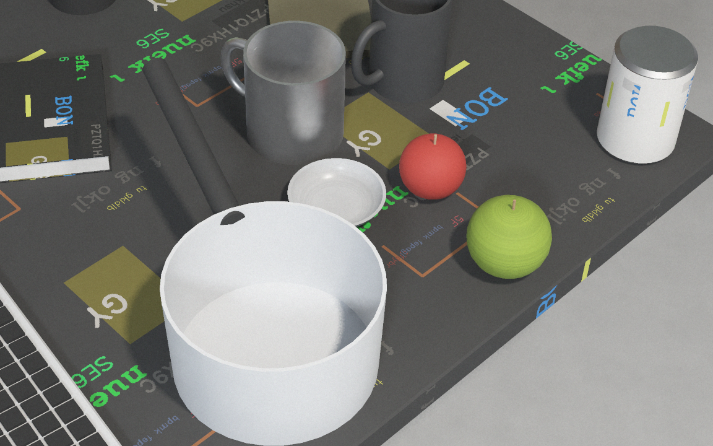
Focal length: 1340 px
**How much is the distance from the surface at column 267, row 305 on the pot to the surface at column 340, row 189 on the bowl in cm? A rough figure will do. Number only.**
15

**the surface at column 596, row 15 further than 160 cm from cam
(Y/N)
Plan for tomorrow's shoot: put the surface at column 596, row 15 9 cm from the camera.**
Y.

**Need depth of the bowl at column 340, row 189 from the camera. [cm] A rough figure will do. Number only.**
121

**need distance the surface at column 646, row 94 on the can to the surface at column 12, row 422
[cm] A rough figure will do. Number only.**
60

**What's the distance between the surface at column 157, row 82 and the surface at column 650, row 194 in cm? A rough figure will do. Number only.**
45

